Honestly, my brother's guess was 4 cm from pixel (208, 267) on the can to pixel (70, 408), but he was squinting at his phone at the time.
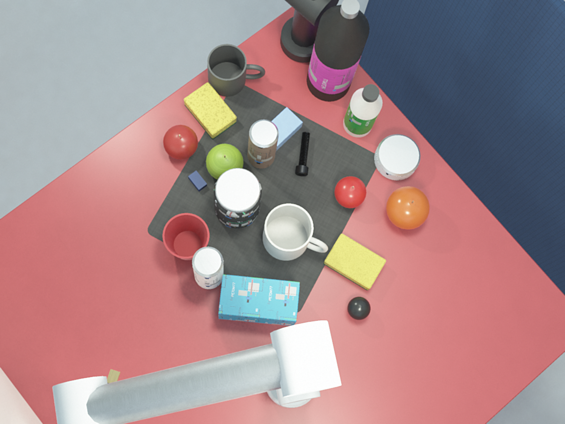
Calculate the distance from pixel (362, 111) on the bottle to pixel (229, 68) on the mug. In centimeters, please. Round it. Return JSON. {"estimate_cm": 30}
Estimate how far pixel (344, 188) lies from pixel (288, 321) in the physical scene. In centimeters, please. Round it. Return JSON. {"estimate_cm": 27}
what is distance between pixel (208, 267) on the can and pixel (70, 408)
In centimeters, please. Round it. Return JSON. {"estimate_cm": 42}
